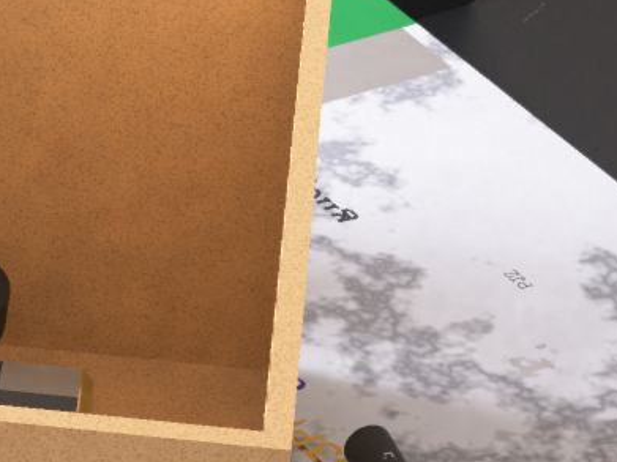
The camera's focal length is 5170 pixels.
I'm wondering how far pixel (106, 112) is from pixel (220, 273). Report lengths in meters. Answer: 0.09
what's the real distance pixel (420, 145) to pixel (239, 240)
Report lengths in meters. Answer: 0.23
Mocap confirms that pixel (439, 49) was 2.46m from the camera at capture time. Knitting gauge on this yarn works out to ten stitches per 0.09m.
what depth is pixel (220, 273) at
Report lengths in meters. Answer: 2.19
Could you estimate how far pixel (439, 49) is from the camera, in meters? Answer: 2.46
